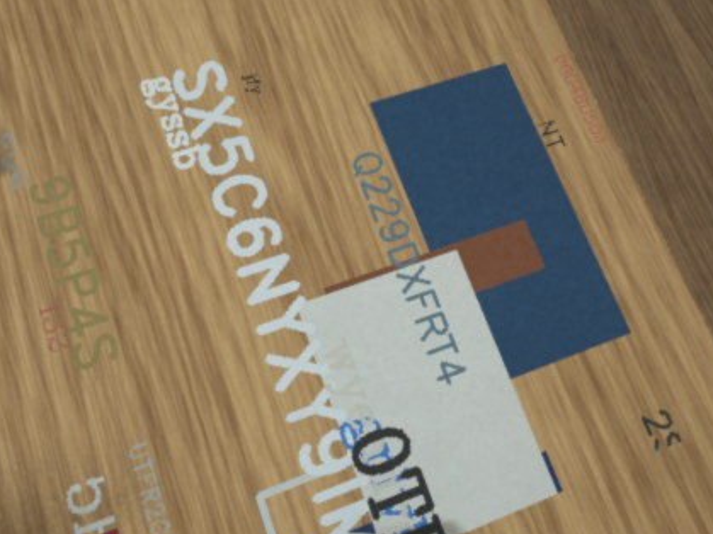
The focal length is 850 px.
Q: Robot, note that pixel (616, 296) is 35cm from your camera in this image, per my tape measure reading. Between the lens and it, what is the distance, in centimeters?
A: 35cm.
